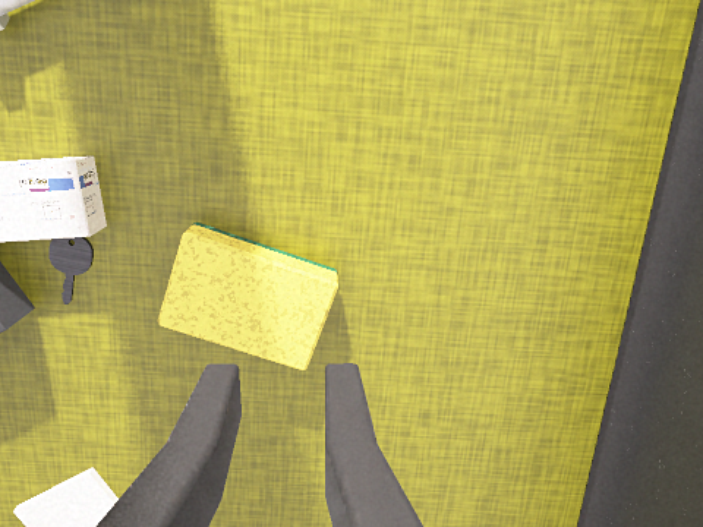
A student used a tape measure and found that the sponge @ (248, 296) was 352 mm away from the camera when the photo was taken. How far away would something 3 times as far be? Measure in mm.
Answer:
1056
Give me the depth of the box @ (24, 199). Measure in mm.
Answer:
328
